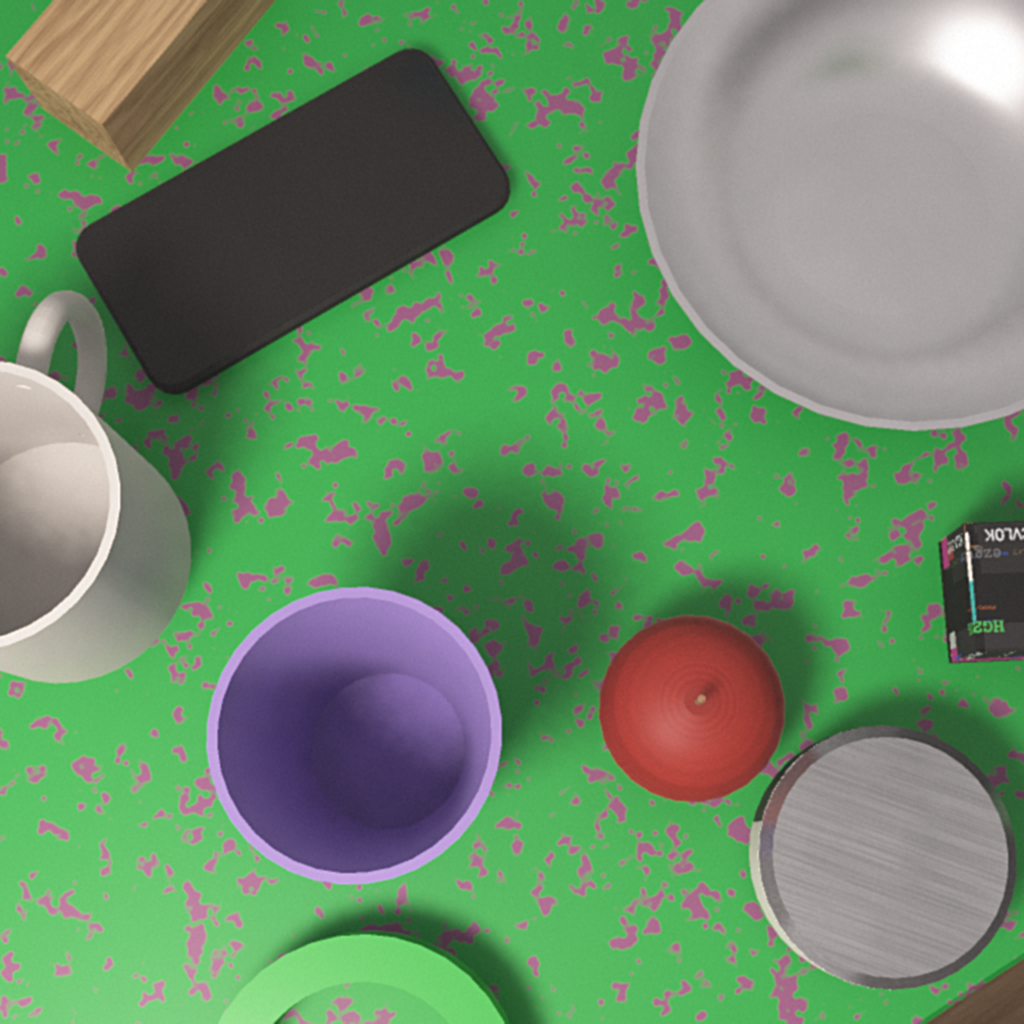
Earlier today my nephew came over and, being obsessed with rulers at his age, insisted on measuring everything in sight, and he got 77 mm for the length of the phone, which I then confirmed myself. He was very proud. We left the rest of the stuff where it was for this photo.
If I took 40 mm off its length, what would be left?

37 mm.

